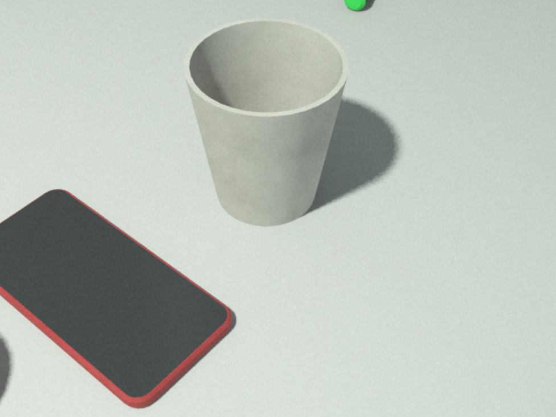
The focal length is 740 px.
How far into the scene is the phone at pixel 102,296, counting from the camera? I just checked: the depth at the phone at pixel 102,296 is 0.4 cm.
That 0.4 cm doesn't fit this picture. I'd estimate 0.395 meters.
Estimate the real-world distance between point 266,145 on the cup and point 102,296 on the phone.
0.118 meters
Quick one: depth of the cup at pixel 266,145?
0.382 meters
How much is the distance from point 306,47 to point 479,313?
0.176 meters
